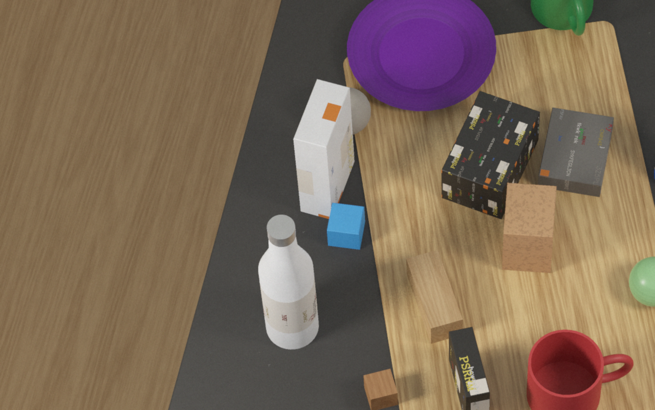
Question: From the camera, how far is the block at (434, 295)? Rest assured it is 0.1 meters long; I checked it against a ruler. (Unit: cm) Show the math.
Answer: Actual span = 10.0 cm (your figure)
Opposite edges: (420, 254), (448, 336)
Span in pixels = √((448 − 420)² + (336 − 254)²) = 87 px
Focal length ≈ 2610 px
Depth = focal length × actual span ÷ span in pixels = 2610 × 10.0 ÷ 87 = 300.0 cm
